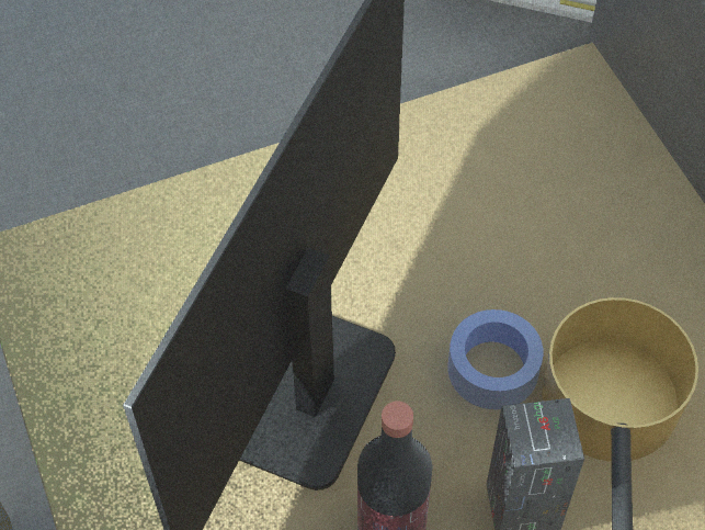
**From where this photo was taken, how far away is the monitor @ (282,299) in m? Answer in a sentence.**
The range from the camera to the monitor @ (282,299) is 1.34 metres.

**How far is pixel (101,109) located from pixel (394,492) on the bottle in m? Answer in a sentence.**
Measured in 3D, the distance from pixel (394,492) on the bottle to pixel (101,109) is 1.81 metres.

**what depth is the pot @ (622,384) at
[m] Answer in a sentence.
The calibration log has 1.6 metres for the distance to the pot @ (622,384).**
The pot @ (622,384) sits 1.6 metres from the camera.

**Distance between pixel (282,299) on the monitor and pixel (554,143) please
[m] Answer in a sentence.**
The direct distance between pixel (282,299) on the monitor and pixel (554,143) works out to 0.61 metres.

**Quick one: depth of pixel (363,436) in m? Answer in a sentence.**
The range from the camera to pixel (363,436) is 1.57 metres.

